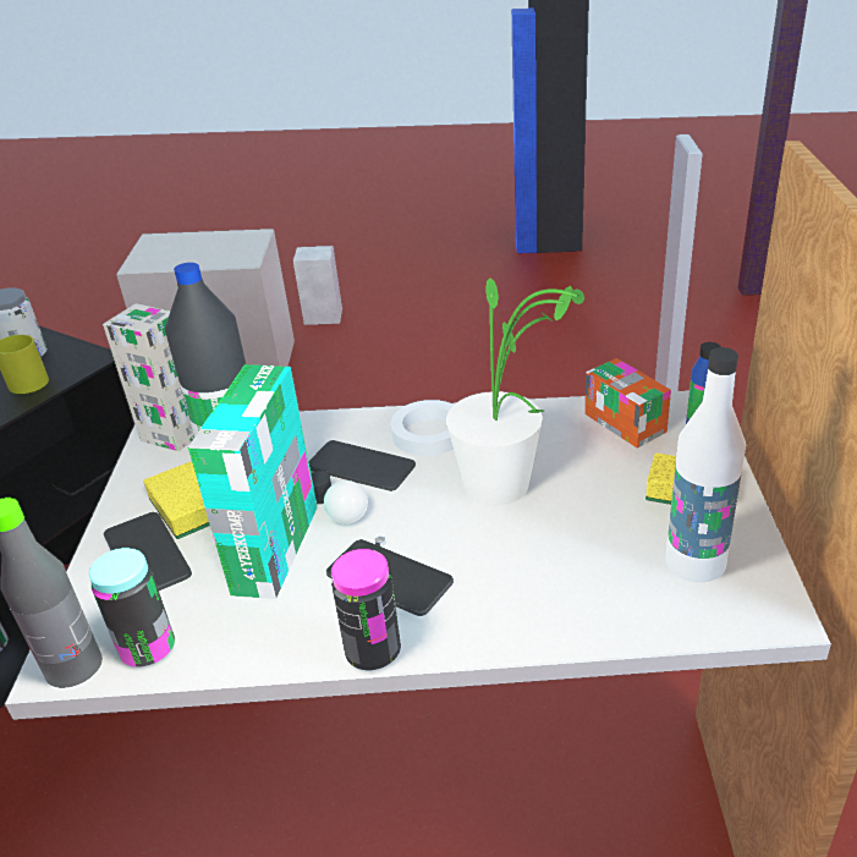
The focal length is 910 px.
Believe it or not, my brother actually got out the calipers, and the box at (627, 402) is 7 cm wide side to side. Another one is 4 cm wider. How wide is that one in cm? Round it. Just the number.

11

